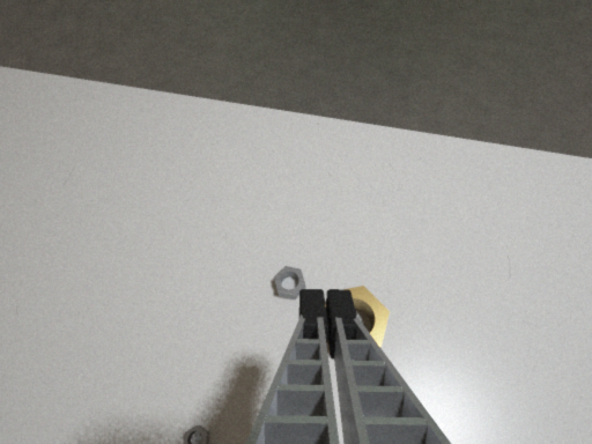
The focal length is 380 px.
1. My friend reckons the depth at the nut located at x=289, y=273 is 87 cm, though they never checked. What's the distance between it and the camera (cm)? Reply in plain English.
That's 26.5 centimeters.
